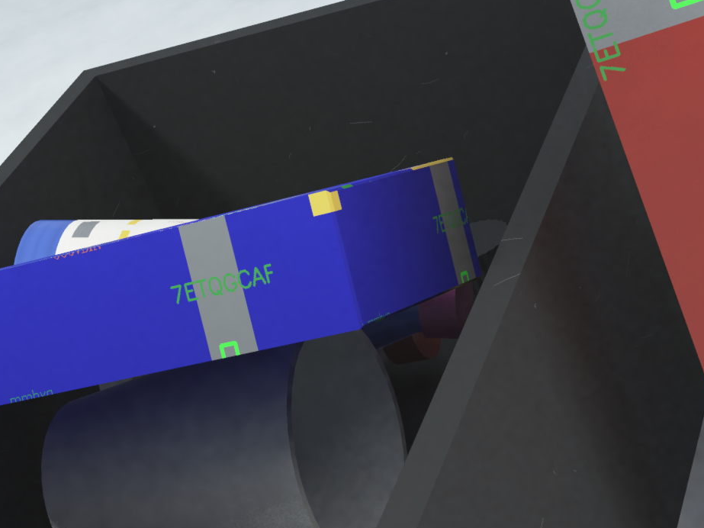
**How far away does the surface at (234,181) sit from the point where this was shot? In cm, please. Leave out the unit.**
87.3

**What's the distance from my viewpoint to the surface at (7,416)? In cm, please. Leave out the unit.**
76.3

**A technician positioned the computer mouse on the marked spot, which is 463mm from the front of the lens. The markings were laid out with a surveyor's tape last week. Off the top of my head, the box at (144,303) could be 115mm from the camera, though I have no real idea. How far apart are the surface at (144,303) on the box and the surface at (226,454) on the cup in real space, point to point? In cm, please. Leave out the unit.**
7.7

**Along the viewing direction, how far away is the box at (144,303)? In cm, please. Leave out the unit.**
58.5

